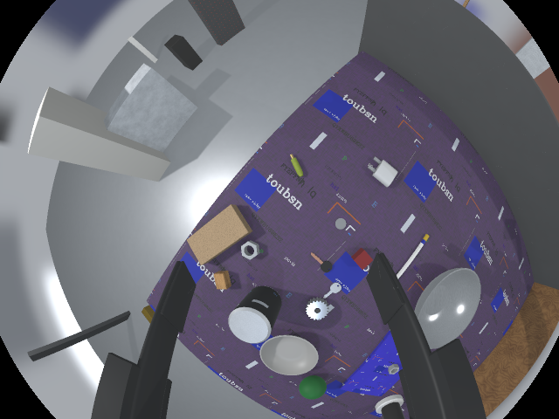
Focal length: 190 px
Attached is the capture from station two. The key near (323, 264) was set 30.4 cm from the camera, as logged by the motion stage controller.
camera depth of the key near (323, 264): 30.4 cm.
